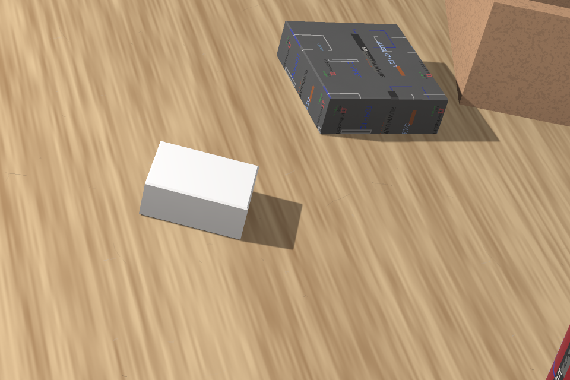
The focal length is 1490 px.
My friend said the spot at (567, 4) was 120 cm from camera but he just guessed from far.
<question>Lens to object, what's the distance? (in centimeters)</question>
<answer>109</answer>
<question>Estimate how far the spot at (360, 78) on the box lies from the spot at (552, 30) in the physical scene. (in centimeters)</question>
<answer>12.5</answer>
